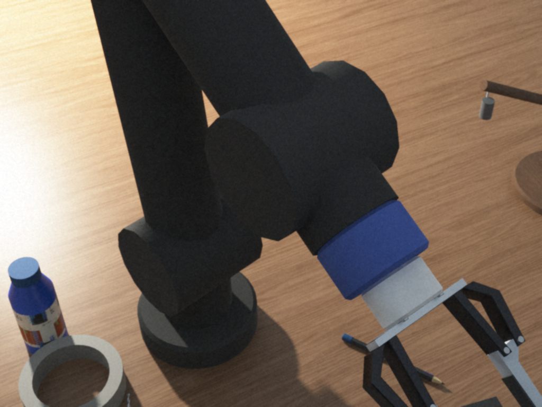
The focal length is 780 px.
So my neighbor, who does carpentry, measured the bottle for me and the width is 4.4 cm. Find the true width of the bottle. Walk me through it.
True span = 4.4 cm (from the question)
No estimate is needed, so the answer is 4.4 cm.
